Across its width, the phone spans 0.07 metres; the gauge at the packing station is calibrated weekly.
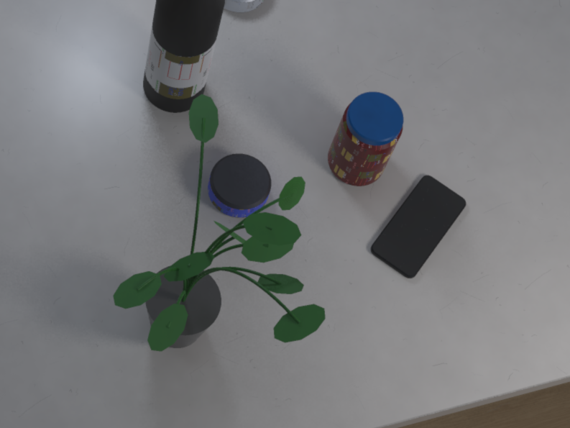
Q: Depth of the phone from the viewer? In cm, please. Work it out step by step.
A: Real span = 7.0 cm (from the question)
Edge pixels: (397, 211), (439, 241)
Span in pixels = sqrt((439 - 397)^2 + (241 - 211)^2) = 52 px
Focal length ≈ 1600 px
Depth = focal length * real span / span in pixels = 1600 * 7.0 / 52 = 215.4 cm
